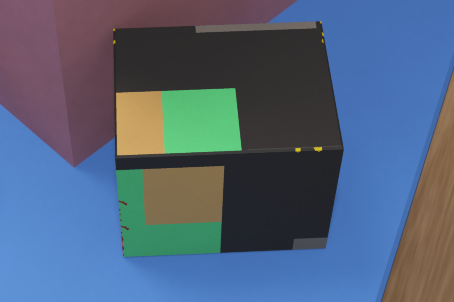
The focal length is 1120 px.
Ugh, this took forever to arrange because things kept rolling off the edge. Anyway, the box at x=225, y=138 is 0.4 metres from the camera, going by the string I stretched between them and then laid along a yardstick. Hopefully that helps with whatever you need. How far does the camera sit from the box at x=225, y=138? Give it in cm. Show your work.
Distance from the camera ~ 40.0 cm, as given
So the depth is 40.0 cm.
